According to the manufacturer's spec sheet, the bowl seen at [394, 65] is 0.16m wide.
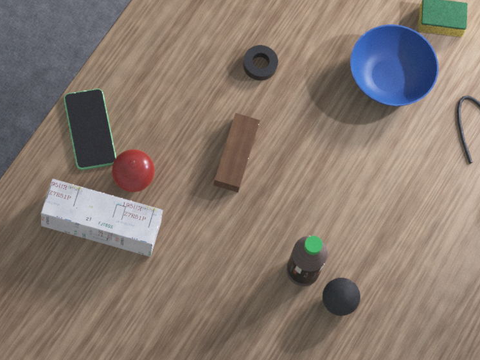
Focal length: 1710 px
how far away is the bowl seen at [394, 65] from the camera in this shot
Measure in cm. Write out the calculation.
Real size ≈ 16.0 cm (given)
Endpoints: (351, 65), (437, 65)
Size in the image = 437 − 351 = 86 px
Depth = focal length × real size / size in the image = 1710 × 16.0 / 86 = 318.1 cm
